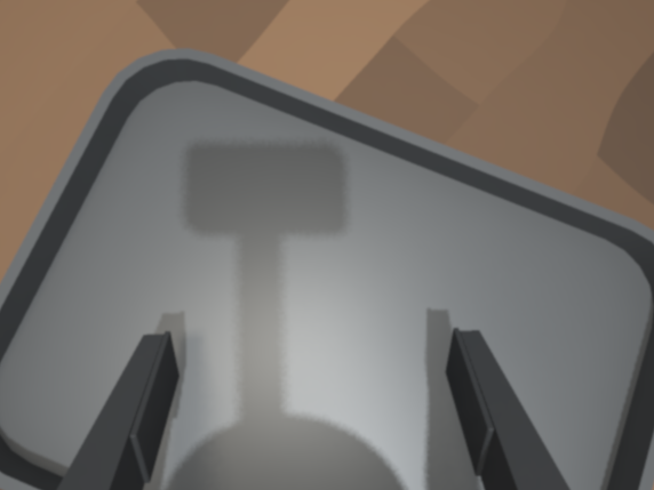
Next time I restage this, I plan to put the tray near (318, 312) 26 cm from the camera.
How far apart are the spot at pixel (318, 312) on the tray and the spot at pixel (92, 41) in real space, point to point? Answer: 12.8 cm
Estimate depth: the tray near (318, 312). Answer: 17.2 cm
